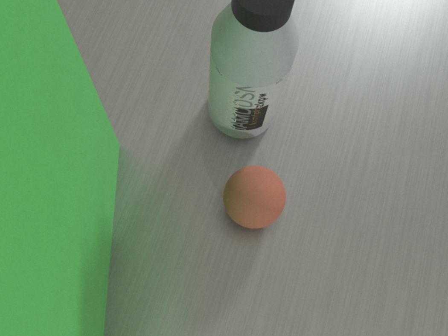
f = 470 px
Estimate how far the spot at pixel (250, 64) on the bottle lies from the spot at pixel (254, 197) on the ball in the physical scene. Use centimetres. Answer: 7.9 cm
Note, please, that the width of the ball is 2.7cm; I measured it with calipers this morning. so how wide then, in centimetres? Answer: 2.7 cm
